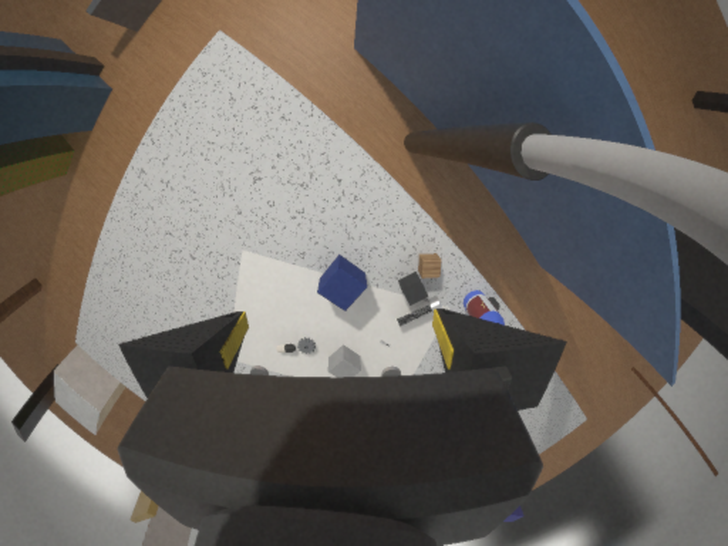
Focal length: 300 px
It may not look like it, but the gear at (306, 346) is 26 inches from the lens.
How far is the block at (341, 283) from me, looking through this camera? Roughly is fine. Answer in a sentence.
The range from the camera to the block at (341, 283) is 21 inches.
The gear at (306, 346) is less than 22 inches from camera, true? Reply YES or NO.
NO.
